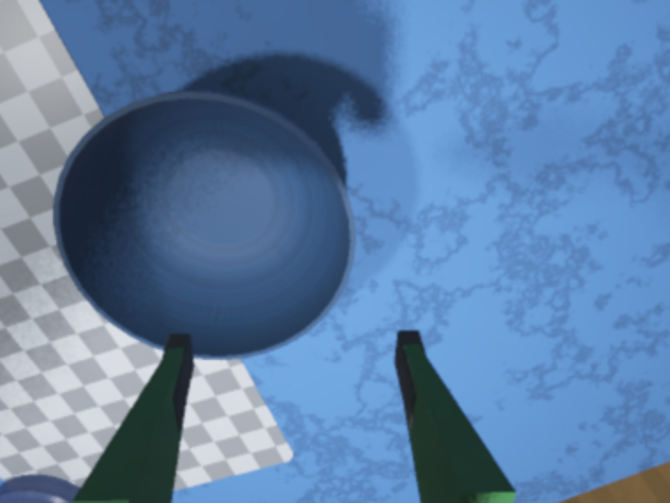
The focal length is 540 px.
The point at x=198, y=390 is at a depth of 412 mm.
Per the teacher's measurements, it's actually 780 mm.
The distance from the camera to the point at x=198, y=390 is 780 mm.
